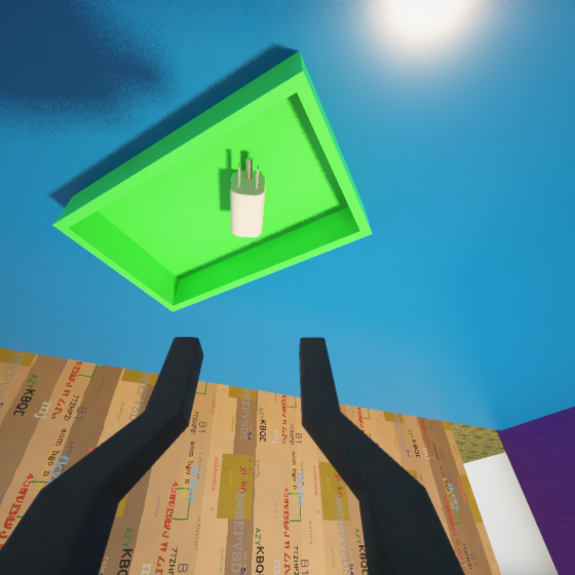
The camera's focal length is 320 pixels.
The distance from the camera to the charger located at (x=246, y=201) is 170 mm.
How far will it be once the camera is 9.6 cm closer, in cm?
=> 7.4
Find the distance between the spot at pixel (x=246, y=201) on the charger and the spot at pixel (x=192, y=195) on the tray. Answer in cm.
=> 4.5
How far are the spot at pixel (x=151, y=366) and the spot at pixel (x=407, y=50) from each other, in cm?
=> 36
